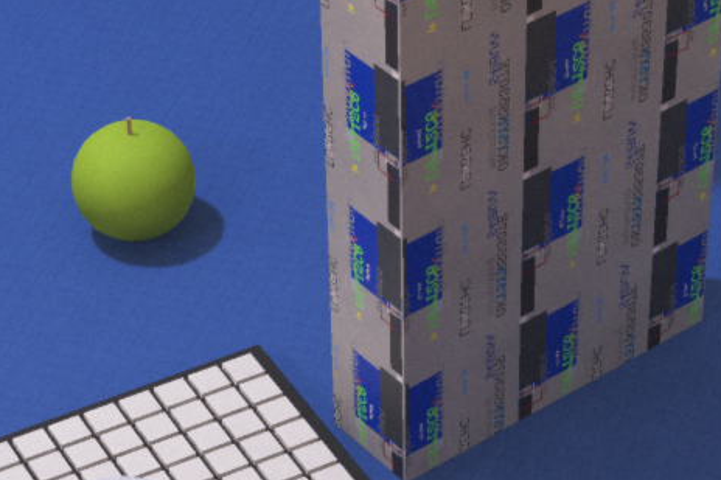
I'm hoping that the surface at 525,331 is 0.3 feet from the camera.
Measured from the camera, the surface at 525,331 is 4.5 feet away.
